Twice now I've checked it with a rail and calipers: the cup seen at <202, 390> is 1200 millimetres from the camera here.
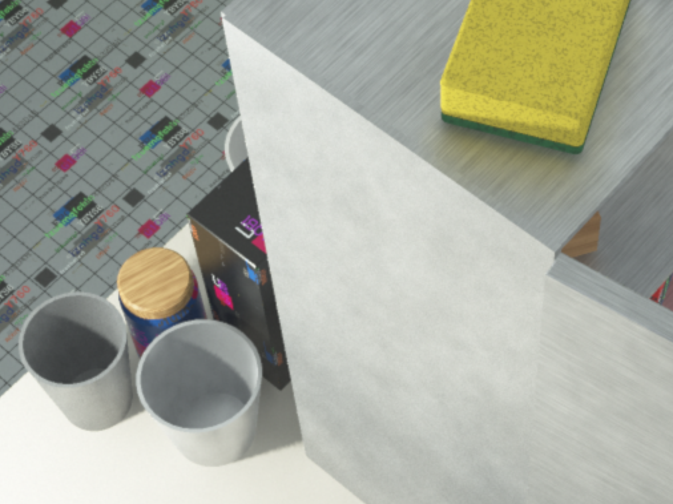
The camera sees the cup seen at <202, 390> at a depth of 1200 millimetres.
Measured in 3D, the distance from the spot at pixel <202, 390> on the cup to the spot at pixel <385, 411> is 235 millimetres.
